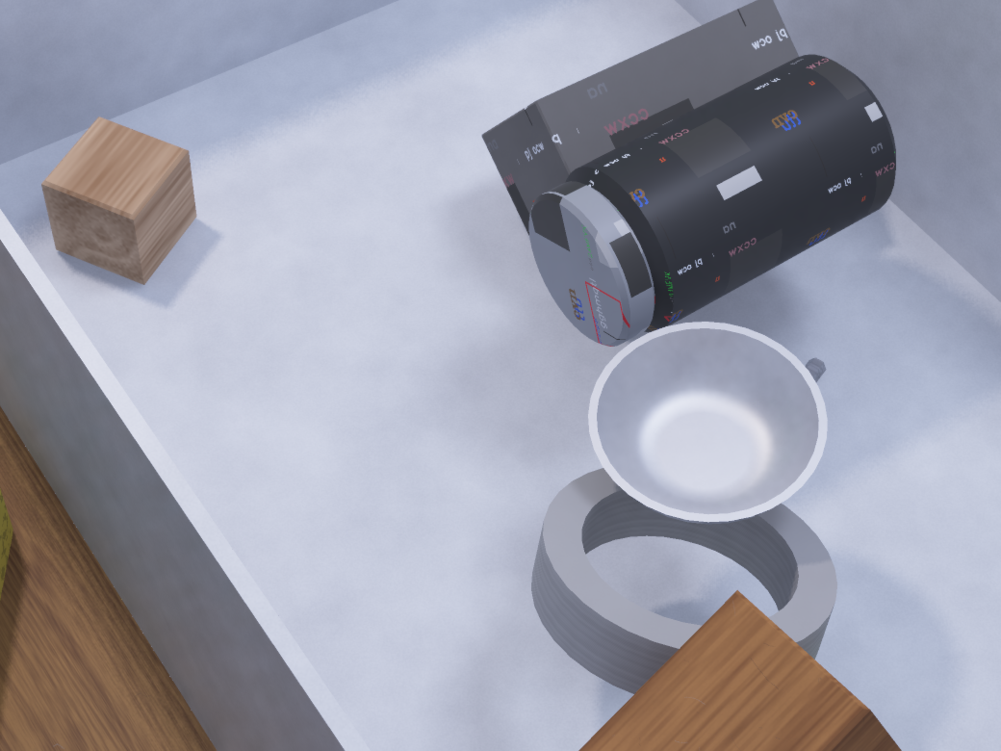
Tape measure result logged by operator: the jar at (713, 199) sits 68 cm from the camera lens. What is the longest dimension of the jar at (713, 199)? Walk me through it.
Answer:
Depth ≈ 68.0 cm (as stated)
Edge pixels: (547, 285), (885, 113)
Apparent span = √((885 − 547)² + (285 − 113)²) = 379 px
Focal length ≈ 1720 px
True span = depth × apparent span ÷ focal length = 68.0 × 379 ÷ 1720 = 15.0 cm
